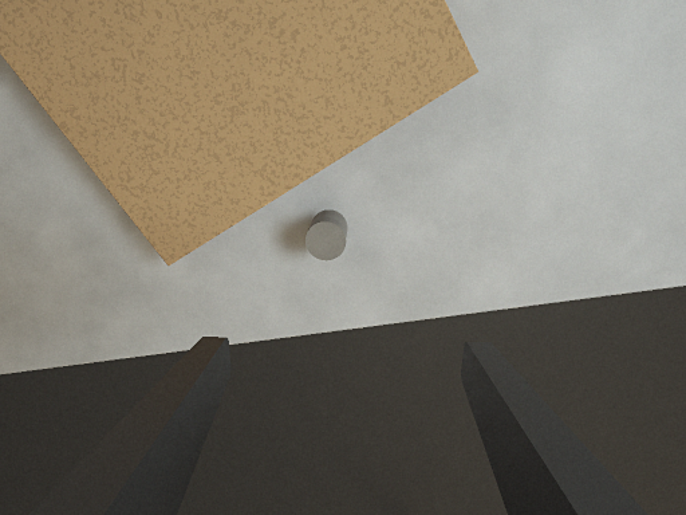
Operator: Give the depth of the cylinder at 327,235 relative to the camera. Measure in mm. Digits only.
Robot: 304
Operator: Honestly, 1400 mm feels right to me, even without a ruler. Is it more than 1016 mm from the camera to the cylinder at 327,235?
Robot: nope
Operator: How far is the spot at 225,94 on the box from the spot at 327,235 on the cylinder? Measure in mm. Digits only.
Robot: 114
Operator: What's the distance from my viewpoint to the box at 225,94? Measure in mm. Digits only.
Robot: 271
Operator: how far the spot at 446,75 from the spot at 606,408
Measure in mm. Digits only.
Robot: 1292
